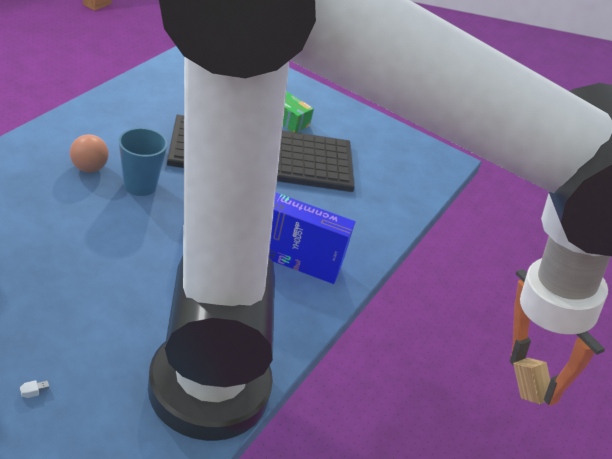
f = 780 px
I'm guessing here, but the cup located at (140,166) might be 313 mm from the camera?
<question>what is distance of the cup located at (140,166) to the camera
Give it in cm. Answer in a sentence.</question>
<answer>It's 110.9 centimetres away.</answer>
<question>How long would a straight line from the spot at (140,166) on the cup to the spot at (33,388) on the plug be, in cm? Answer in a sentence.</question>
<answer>They're about 37.2 centimetres apart.</answer>
